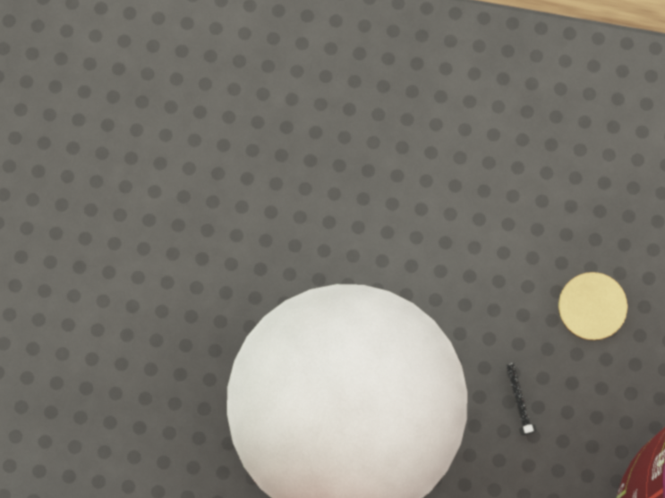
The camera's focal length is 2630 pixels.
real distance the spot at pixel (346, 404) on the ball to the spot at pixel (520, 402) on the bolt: 9.1 centimetres
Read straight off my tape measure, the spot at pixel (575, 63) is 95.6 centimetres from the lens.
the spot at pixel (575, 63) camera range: 95.6 centimetres
